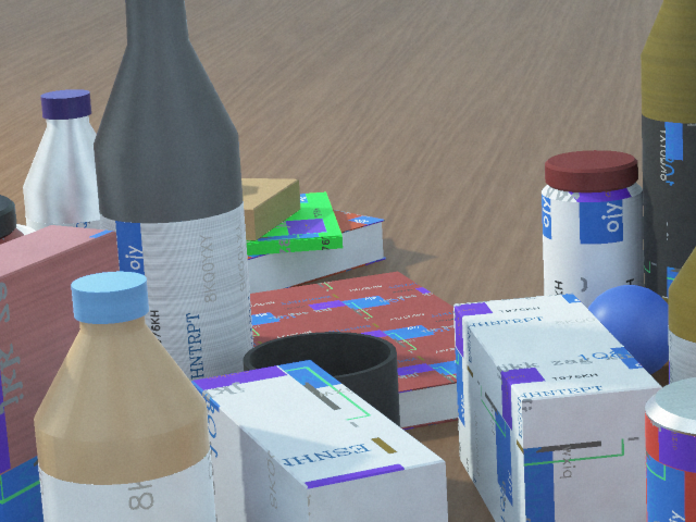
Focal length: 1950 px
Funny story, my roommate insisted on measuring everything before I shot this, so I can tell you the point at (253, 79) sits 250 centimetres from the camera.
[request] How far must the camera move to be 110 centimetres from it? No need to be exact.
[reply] That would be 140 centimetres.
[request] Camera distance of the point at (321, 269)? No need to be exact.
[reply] That's 157 centimetres.
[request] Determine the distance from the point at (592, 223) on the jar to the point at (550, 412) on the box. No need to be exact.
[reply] 36 centimetres
